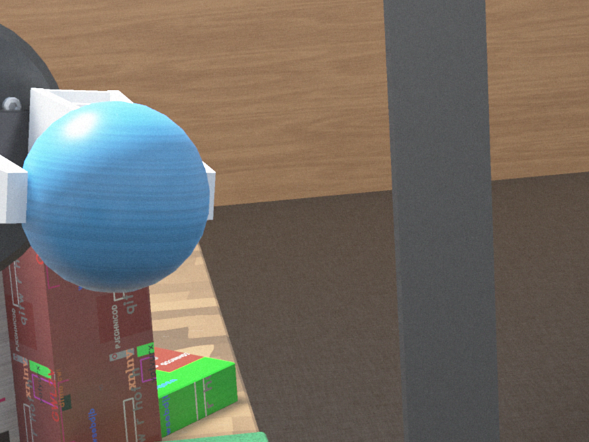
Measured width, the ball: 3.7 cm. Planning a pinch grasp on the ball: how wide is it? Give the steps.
Real size = 3.7 cm (given)
Answer: 3.7 cm
